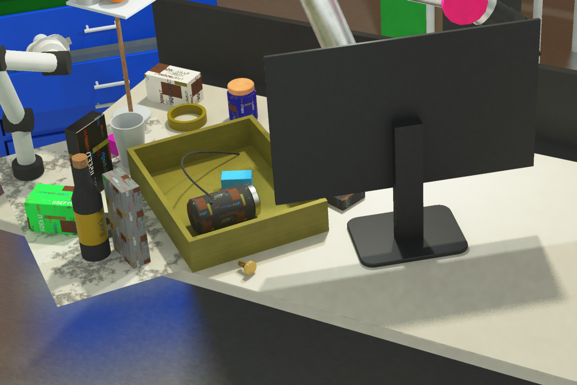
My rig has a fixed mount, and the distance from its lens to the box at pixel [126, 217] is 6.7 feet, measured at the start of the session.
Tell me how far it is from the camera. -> 6.7 feet
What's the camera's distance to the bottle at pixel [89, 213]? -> 6.8 feet
